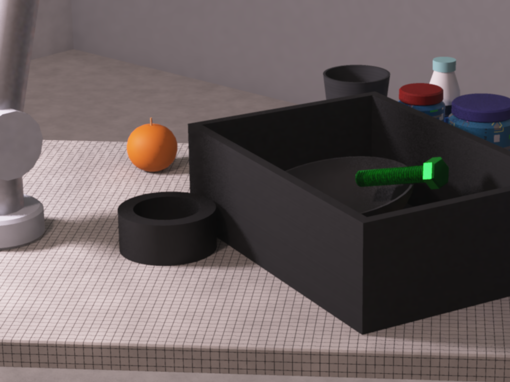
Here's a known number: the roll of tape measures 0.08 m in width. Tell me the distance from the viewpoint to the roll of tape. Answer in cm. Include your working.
True size ≈ 8.0 cm (your figure)
Opposite edges: (118, 230), (216, 227)
Size in pixels = sqrt((216 - 118)^2 + (230 - 227)^2) = 98 px
Focal length ≈ 1600 px
Distance from the camera = focal length * true size / size in pixels = 1600 * 8.0 / 98 = 130.6 cm
